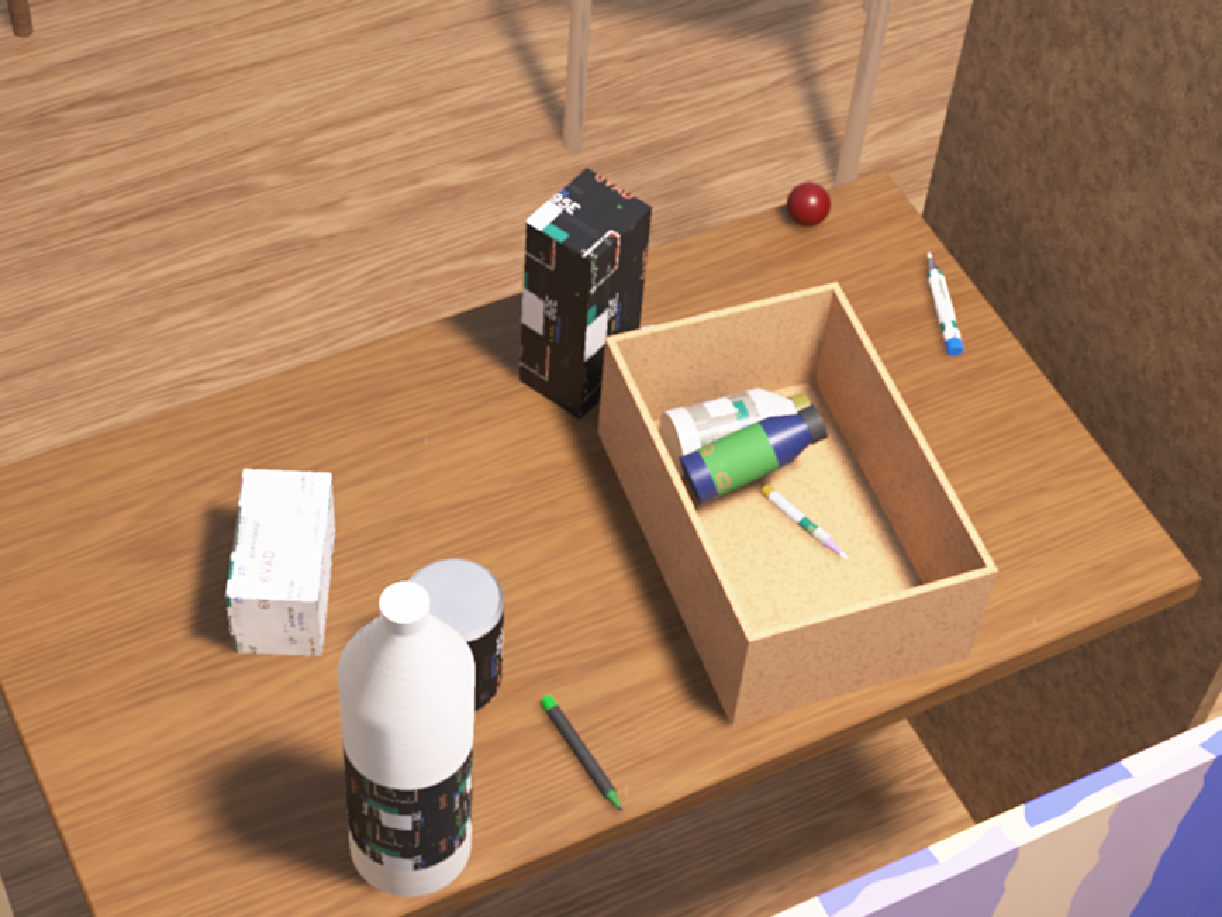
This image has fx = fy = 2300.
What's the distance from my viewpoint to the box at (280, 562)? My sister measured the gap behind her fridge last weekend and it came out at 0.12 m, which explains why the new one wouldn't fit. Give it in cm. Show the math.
Physical size ≈ 7.4 cm
Opposite edges: (232, 557), (330, 567)
Size in the image = √((330 − 232)² + (567 − 557)²) = 99 px
Depth = focal length × physical size ÷ size in the image = 2300 × 7.4 ÷ 99 = 171.9 cm
